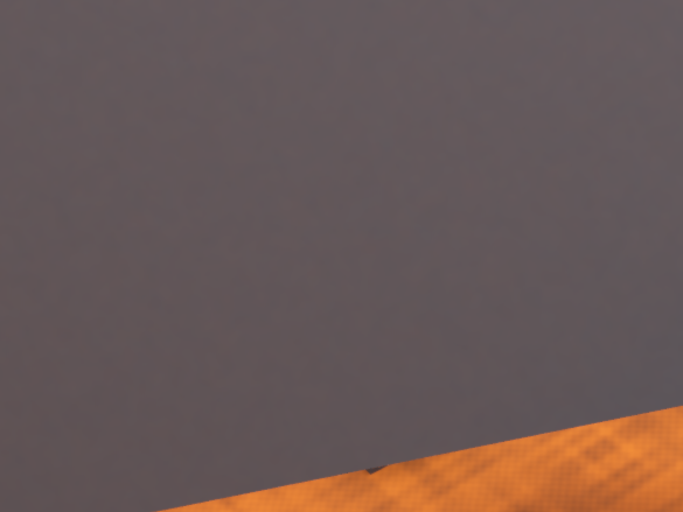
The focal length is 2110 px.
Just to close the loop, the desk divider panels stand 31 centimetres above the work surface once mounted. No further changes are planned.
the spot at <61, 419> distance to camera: 37 centimetres
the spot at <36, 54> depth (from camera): 32 centimetres
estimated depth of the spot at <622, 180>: 35 centimetres
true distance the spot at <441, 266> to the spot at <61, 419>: 7 centimetres
